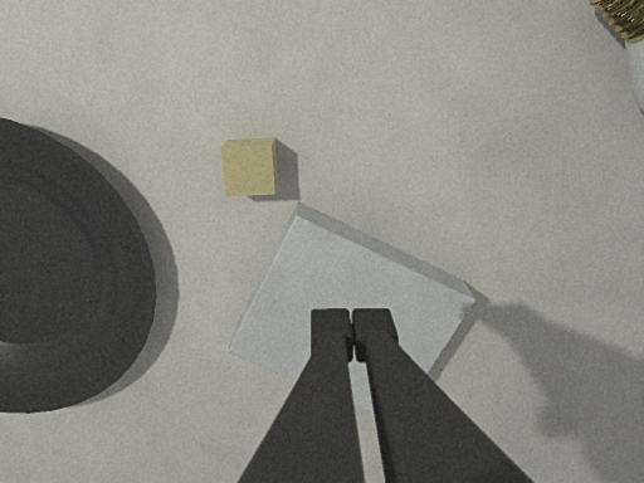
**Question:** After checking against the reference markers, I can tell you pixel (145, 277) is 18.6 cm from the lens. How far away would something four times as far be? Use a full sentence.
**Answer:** That comes to 74.4 cm.

